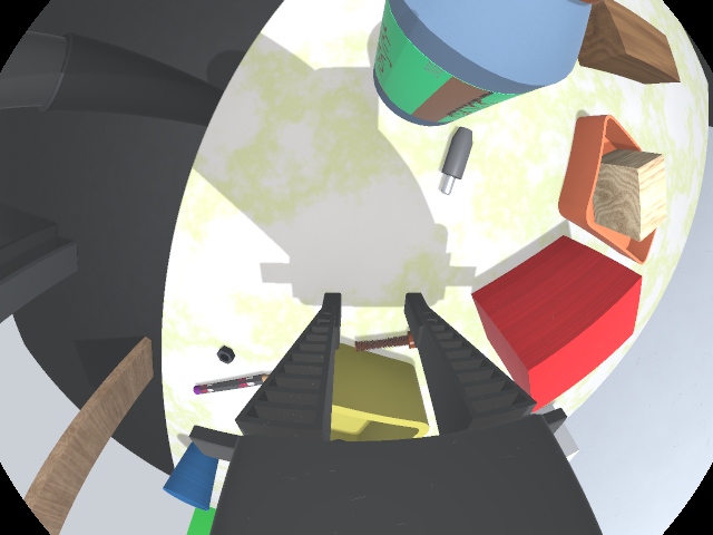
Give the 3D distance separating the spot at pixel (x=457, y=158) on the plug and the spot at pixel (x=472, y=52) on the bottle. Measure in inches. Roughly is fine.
3 inches.

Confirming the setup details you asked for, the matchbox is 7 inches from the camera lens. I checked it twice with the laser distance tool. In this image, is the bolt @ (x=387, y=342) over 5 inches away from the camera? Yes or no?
Yes.

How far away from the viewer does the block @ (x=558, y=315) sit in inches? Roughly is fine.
4 inches.

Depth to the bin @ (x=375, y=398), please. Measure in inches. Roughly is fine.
5 inches.

